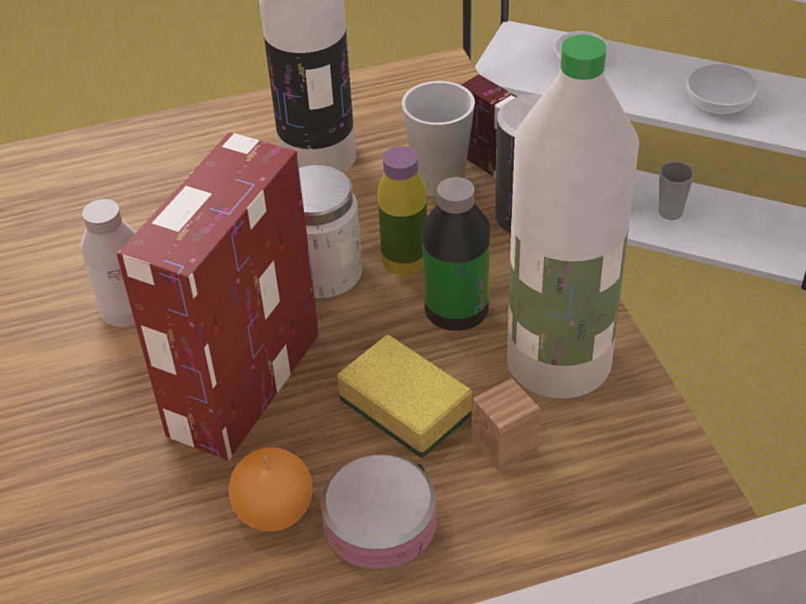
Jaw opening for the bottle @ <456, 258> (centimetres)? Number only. 5.5
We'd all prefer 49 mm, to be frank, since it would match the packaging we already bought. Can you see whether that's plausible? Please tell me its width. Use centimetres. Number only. 5.5
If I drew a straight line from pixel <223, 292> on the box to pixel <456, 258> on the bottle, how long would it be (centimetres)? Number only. 21.4
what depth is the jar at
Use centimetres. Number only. 106.4
